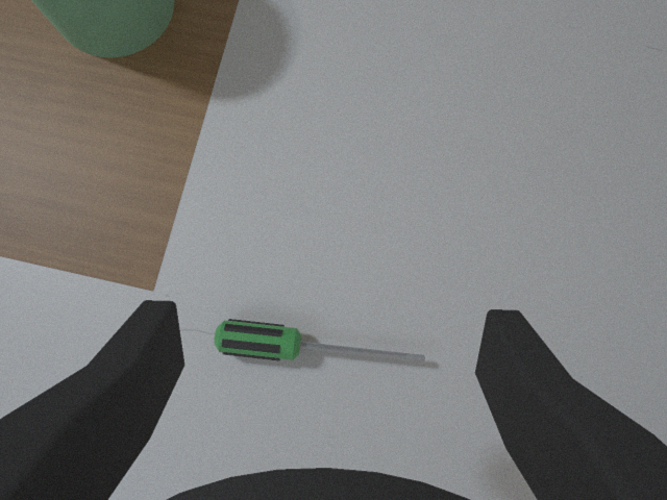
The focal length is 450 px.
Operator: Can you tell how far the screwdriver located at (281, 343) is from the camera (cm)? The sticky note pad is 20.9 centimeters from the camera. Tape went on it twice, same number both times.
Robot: 23.9
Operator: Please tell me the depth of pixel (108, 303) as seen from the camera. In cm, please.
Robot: 25.8
